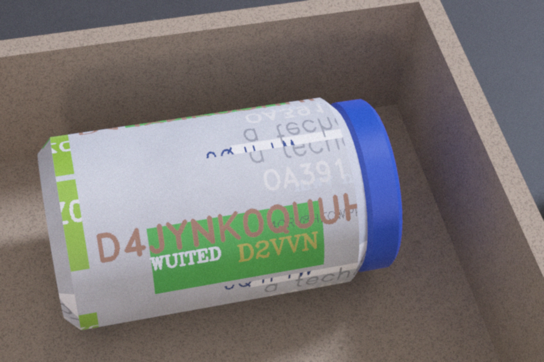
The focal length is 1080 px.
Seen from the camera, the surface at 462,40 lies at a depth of 0.587 m.
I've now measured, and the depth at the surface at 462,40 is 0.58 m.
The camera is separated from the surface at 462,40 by 0.58 m.
